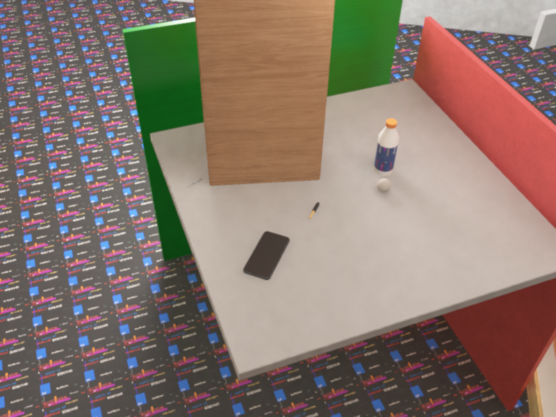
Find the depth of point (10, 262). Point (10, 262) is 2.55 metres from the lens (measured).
2.55 metres

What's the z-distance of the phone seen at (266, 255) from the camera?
1.55 metres

